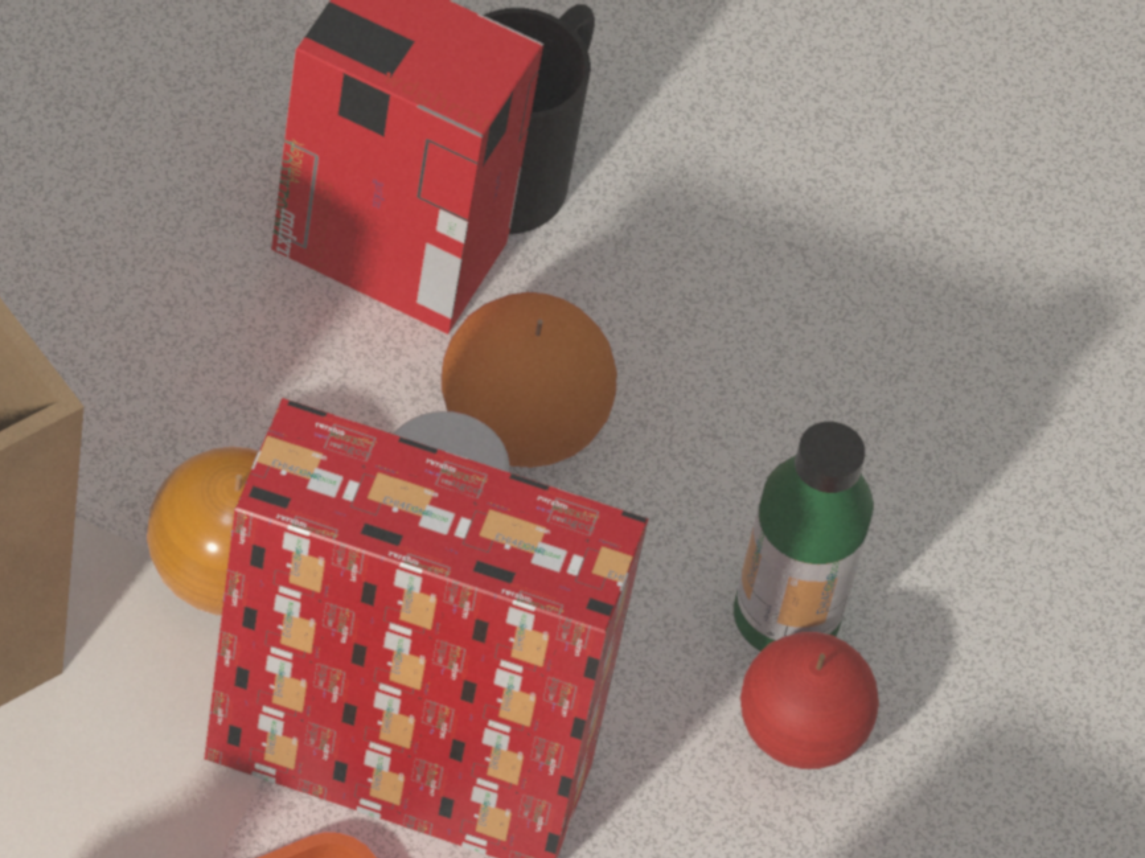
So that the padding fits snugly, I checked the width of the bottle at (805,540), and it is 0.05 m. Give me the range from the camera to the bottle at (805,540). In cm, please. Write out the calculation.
Real size = 5.0 cm (as stated)
Opposite edges: (754, 524), (861, 554)
Size in pixels = sqrt((861 - 754)^2 + (554 - 524)^2) = 111 px
Focal length: about 5920 px
Distance = focal length * real size / size in pixels = 5920 * 5.0 / 111 = 266.7 cm
